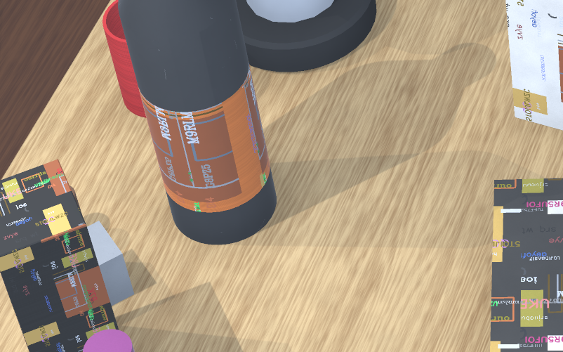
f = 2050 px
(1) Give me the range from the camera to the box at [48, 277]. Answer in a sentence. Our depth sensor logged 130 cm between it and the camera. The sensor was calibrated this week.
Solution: I'll go with the given 130 cm.
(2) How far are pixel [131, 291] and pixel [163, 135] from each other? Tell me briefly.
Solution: Straight line: 12 cm.
